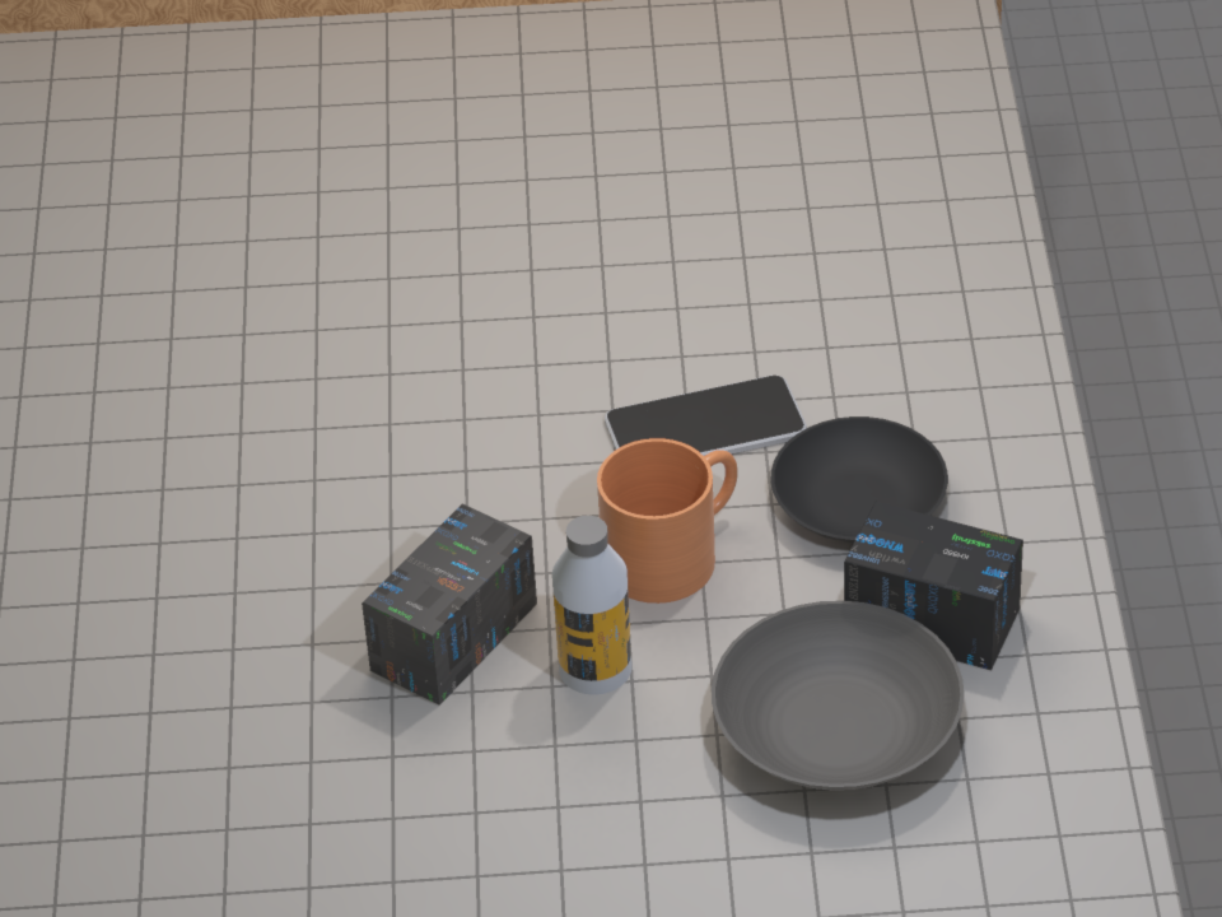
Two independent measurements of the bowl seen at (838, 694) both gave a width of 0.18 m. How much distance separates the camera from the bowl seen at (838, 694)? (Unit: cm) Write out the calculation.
Real size = 18.0 cm (your figure)
Edges: (712, 696), (964, 696)
Size in the image = 964 − 712 = 252 px
Focal length ≈ 3720 px
Distance from the camera = focal length × real size ÷ size in the image = 3720 × 18.0 ÷ 252 = 265.7 cm
